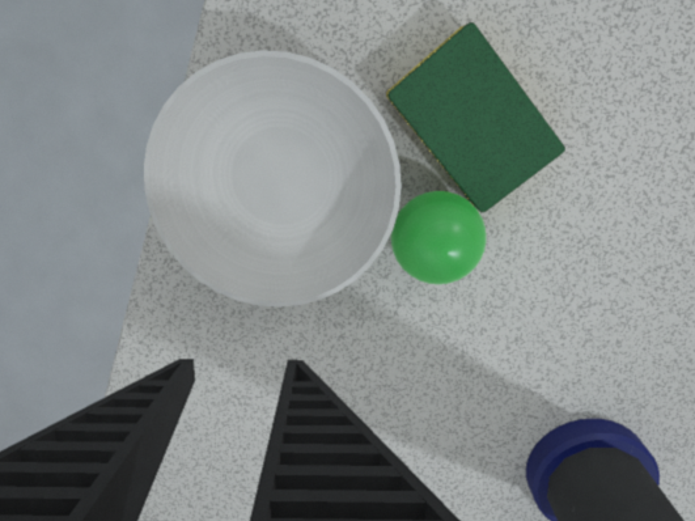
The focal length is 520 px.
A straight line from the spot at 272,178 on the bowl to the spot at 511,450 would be 27.1 centimeters long.
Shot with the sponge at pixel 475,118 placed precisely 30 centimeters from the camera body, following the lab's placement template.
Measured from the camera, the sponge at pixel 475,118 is 30 centimeters away.
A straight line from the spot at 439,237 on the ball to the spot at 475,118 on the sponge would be 7.3 centimeters long.
